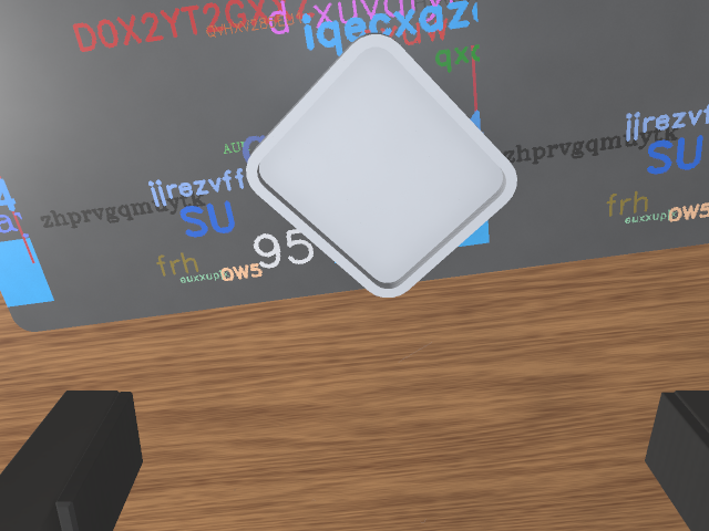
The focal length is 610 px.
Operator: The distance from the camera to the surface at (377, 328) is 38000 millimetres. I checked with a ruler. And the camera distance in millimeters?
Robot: 38000 millimetres can't be right. It looks like about 382 millimetres.
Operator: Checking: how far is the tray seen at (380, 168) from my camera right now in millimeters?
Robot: 334 millimetres
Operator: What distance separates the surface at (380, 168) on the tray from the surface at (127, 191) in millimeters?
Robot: 140 millimetres
